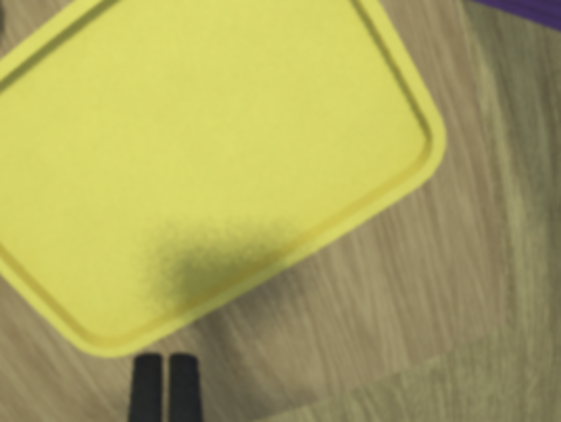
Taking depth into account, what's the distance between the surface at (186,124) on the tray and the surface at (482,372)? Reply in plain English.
1575mm
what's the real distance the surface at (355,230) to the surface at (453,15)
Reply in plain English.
About 125mm, straight-line.
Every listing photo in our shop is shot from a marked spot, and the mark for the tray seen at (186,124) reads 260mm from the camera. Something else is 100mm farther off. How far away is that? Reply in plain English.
That would be 360mm.
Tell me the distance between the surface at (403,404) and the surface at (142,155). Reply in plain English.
1503mm
